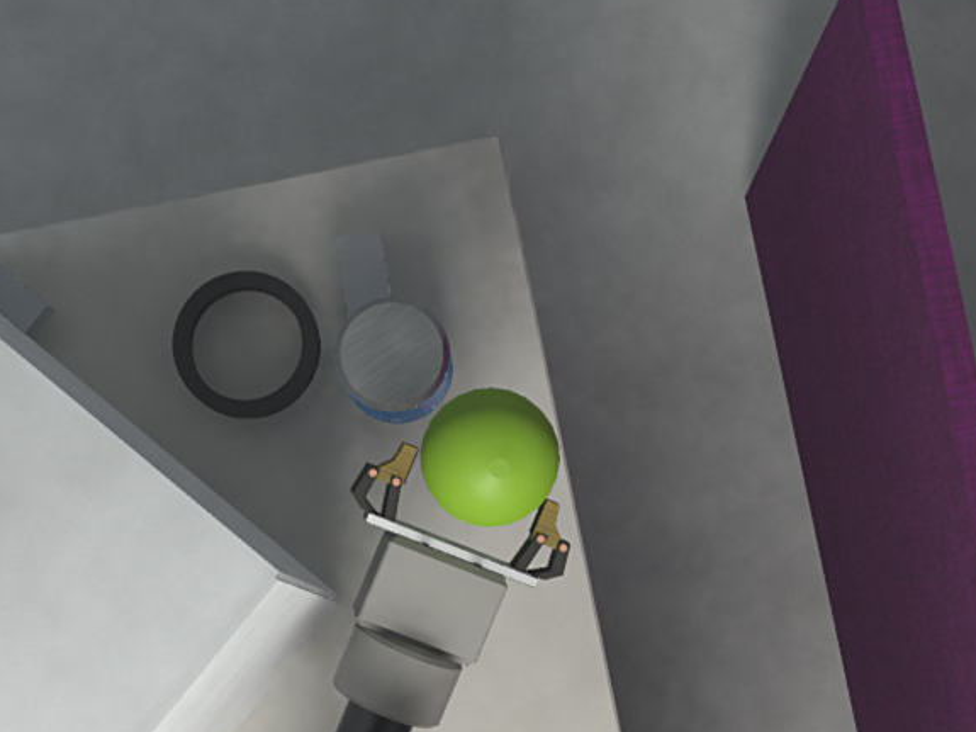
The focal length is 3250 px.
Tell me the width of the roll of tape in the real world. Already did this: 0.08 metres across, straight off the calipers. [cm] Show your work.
Actual span ≈ 8.0 cm (given)
So the width is 8.0 cm.
